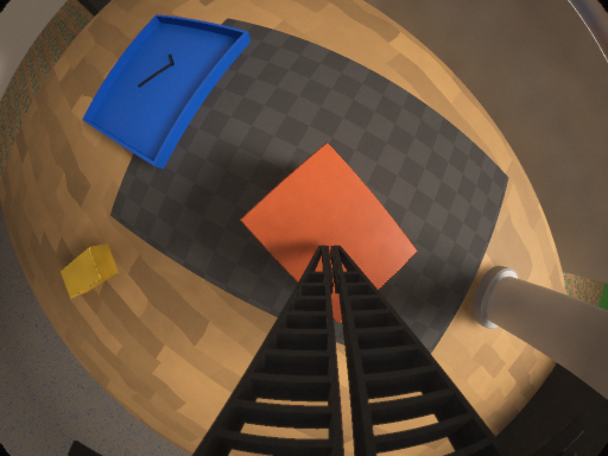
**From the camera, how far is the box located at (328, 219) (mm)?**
Around 139 mm.

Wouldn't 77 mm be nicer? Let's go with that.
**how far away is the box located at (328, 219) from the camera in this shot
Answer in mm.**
Around 139 mm.

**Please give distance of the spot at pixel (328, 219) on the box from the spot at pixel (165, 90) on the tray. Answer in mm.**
Around 248 mm.

